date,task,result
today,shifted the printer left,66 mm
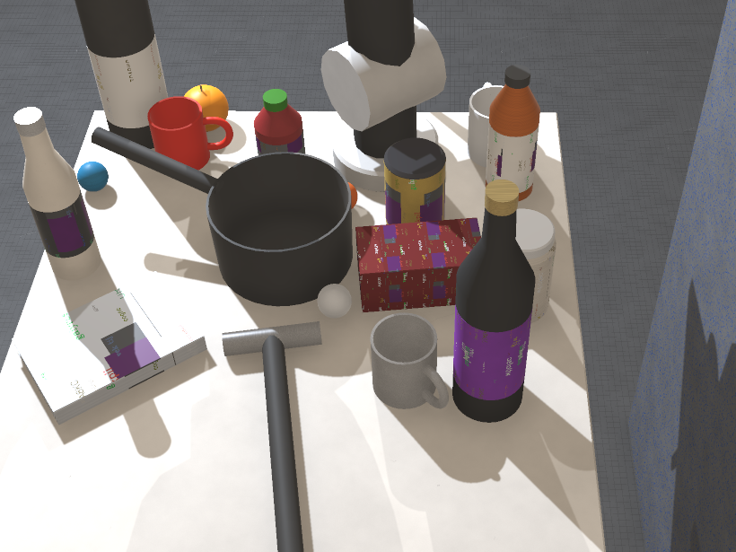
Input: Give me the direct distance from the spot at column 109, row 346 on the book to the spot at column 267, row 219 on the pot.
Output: 270 mm.
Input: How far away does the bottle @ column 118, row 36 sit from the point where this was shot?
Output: 1342 mm.
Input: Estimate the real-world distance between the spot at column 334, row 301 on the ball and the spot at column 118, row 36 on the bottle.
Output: 438 mm.
